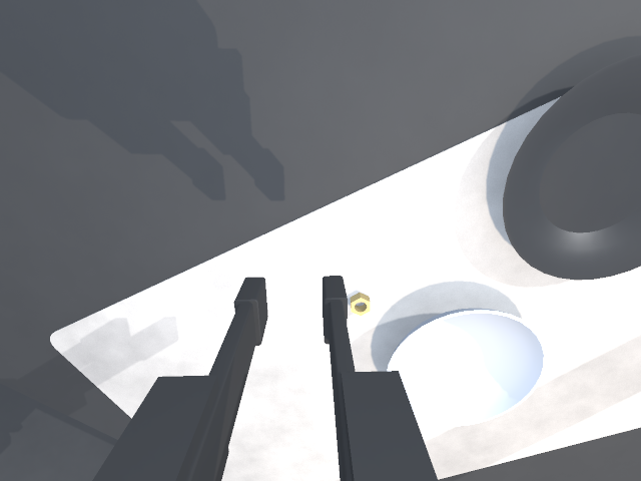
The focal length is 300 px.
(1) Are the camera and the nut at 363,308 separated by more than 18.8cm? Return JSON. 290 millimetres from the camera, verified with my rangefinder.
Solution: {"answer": true}
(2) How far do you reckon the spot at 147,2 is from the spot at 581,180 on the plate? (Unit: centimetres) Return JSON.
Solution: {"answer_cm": 34.4}
